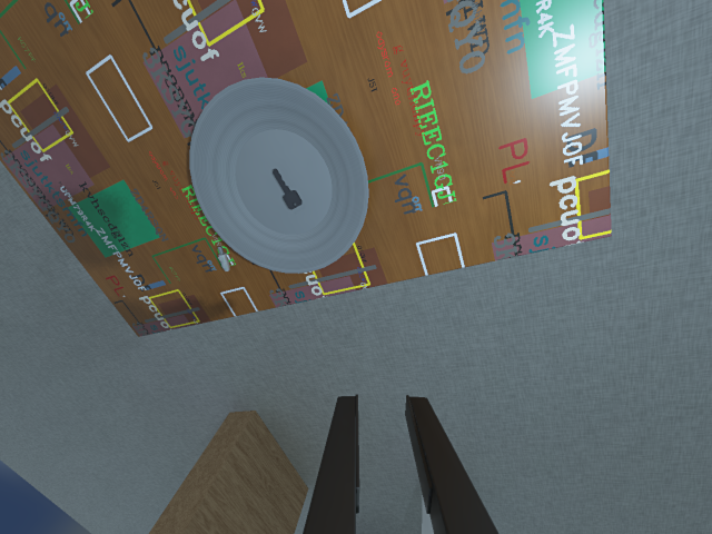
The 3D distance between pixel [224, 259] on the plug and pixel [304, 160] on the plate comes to 18cm.
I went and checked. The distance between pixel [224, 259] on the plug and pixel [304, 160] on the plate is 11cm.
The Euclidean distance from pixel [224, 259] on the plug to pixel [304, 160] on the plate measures 11cm.
